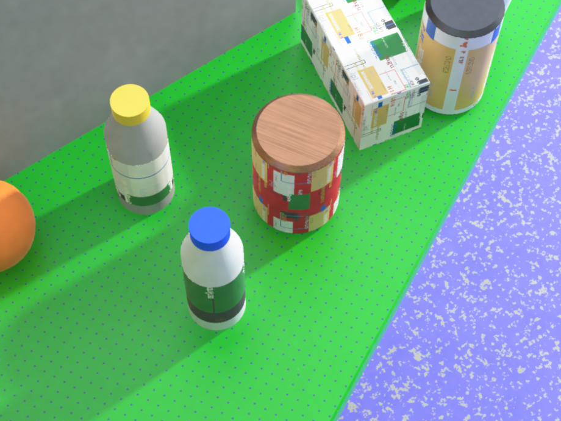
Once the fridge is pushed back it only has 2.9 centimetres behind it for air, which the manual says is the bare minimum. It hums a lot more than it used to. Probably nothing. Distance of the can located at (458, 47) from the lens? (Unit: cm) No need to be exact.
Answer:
~98 centimetres.
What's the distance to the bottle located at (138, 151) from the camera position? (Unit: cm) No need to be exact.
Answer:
~94 centimetres.
